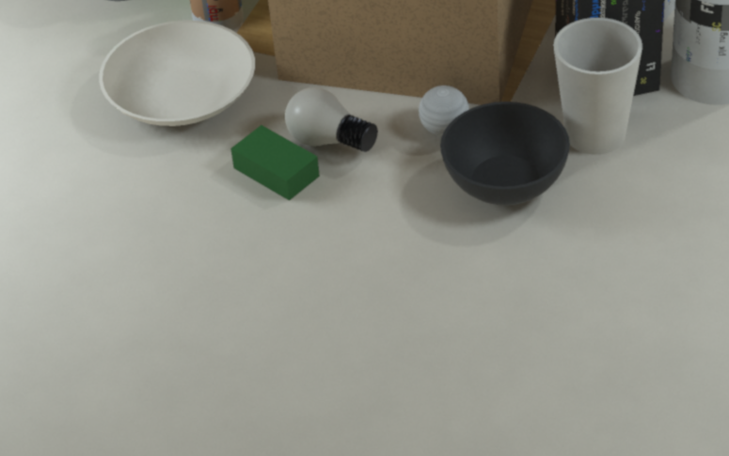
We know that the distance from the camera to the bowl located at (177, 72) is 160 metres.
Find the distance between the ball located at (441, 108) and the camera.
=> Somewhere near 1.6 metres.
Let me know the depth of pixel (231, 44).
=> 1.7 metres, roughly.
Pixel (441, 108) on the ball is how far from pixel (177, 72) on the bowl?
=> Somewhere around 0.26 metres.
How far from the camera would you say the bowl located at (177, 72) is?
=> 160 metres can't be right. It looks like about 1.71 metres.
